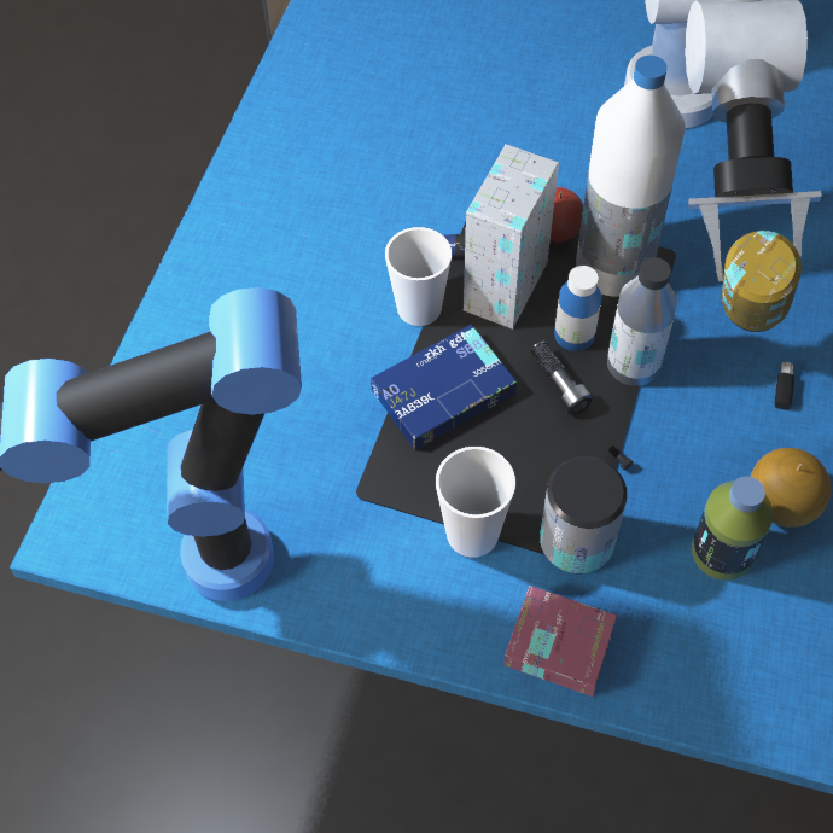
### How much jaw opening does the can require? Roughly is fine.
Approx. 7 cm

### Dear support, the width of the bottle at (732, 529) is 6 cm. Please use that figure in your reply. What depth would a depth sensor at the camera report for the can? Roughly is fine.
Approx. 122 cm

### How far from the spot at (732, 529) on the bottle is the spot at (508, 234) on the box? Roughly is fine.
Approx. 37 cm

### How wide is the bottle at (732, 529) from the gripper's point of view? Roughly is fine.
6 cm

